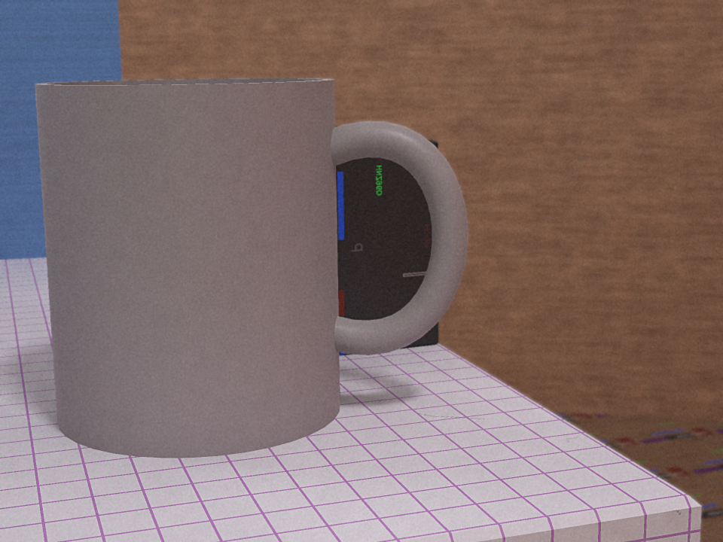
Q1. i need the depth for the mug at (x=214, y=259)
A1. Somewhere near 0.28 metres.

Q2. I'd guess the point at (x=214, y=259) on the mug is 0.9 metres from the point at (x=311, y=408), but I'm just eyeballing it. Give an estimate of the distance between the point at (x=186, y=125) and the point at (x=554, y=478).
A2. 0.123 metres or so.

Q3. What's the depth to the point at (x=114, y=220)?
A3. Looks like 0.279 metres.

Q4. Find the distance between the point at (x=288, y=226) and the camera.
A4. 0.289 metres or so.

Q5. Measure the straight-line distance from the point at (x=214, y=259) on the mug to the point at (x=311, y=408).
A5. approx 0.052 metres

